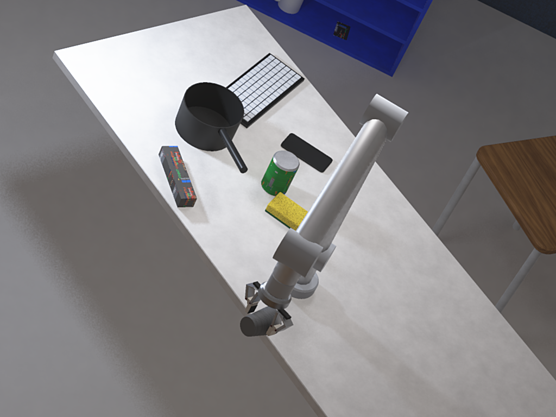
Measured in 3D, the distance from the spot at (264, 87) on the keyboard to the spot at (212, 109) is 0.2 m.
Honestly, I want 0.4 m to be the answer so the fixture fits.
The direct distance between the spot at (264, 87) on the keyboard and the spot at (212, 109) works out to 0.2 m.
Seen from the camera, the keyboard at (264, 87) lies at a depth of 4.8 m.
